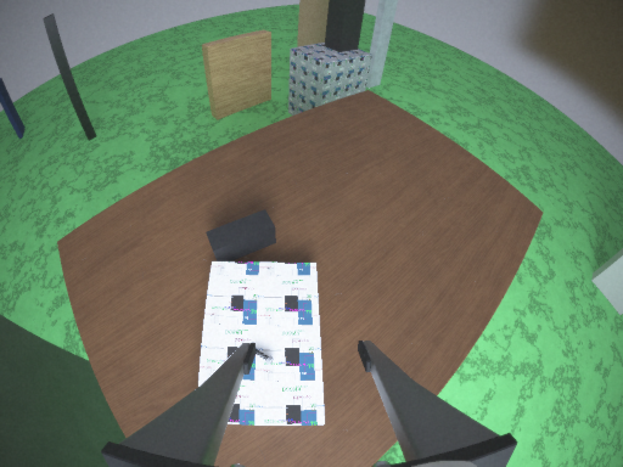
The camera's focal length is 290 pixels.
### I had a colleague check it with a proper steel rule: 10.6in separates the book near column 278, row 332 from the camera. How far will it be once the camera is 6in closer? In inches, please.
4.6

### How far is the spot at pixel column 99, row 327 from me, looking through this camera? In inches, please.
10.4

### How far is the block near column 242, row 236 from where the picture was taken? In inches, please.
12.4

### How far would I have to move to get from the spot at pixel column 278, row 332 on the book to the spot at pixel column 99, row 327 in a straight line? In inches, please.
8.6

